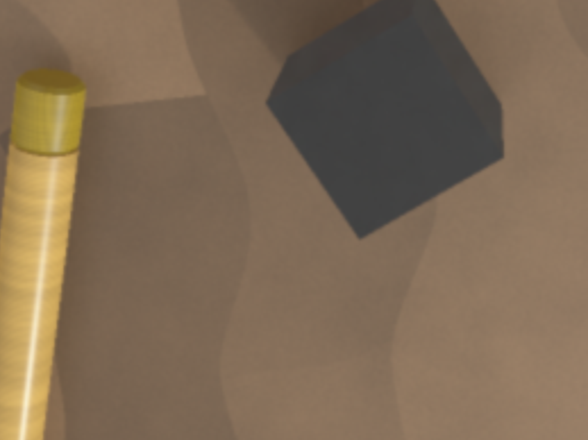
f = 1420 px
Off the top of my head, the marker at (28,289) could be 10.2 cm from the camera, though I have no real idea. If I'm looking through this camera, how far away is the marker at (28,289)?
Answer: Roughly 28.5 cm.
